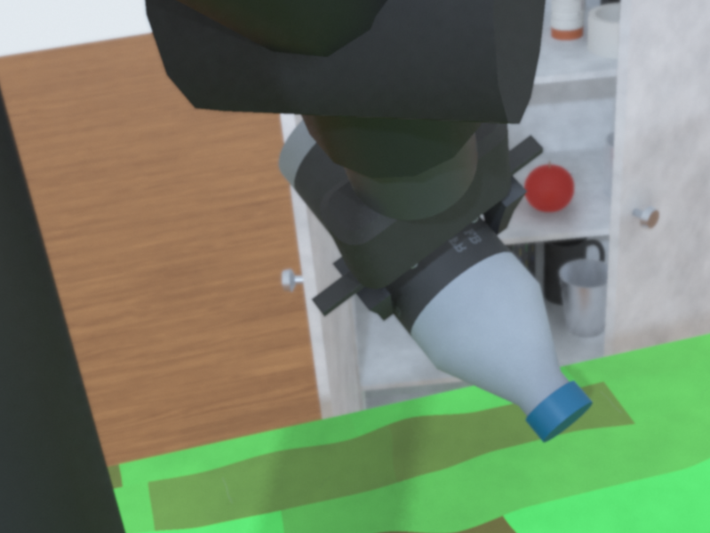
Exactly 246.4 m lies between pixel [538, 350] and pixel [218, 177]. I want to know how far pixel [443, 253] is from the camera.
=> 47.5 cm, roughly.
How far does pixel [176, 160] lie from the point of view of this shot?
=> Looks like 299.5 cm.
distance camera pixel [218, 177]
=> That's 286.8 cm.
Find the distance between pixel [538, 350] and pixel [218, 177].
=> That 246.4 m doesn't fit this picture. I'd estimate 246.4 cm.
